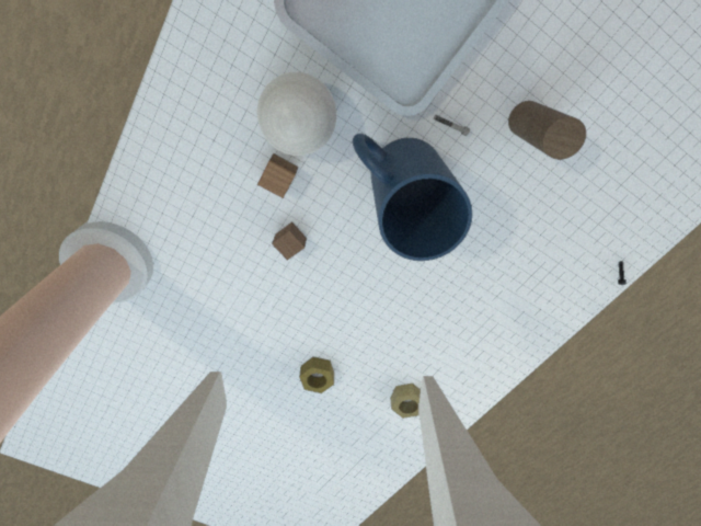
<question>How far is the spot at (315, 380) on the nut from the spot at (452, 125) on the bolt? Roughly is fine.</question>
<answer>They're about 34 centimeters apart.</answer>
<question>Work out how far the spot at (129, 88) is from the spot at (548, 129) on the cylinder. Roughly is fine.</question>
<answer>Close to 98 centimeters.</answer>
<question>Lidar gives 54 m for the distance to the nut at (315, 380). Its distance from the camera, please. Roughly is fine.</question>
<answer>Roughly 54 centimeters. The 54 m figure must have the wrong number or unit.</answer>
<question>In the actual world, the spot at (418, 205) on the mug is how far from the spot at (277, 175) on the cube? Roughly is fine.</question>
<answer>Straight line: 14 centimeters.</answer>
